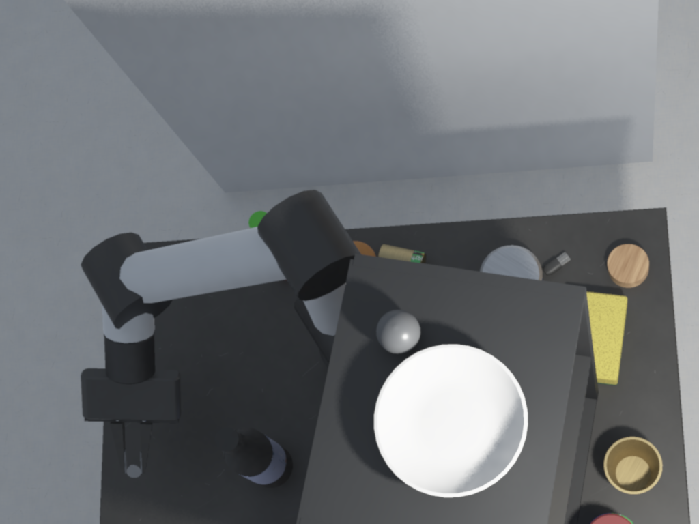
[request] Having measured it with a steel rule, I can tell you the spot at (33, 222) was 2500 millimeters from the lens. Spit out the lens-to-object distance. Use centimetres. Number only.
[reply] 250
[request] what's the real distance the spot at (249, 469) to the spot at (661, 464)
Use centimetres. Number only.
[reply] 45
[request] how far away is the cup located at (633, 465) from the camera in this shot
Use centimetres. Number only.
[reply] 164
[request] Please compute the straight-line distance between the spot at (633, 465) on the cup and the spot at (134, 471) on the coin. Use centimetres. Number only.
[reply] 57
